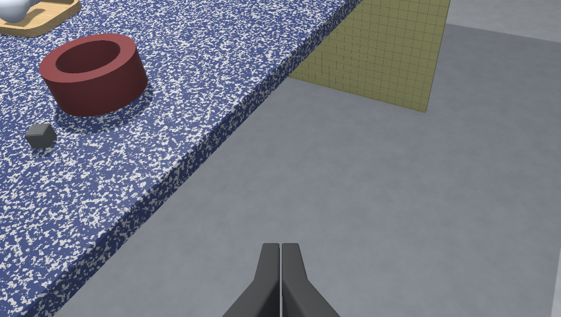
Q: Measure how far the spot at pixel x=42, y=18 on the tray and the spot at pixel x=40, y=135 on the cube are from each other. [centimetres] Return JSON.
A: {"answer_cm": 36.7}
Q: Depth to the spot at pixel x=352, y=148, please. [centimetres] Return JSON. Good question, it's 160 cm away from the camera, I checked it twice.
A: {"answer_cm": 160}
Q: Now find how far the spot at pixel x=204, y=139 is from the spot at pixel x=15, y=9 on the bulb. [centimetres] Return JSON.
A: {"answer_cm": 46.1}
